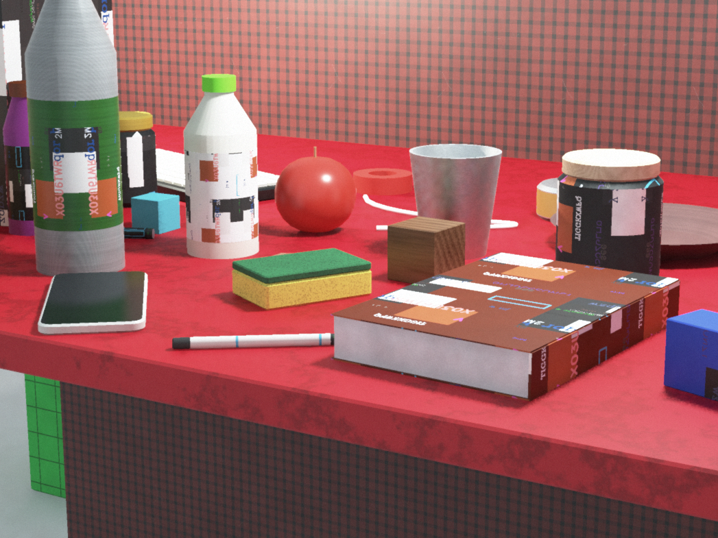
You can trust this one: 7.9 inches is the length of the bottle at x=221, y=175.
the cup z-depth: 61.5 inches.
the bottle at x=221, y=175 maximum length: 7.9 inches.
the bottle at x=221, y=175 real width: 3.1 inches.
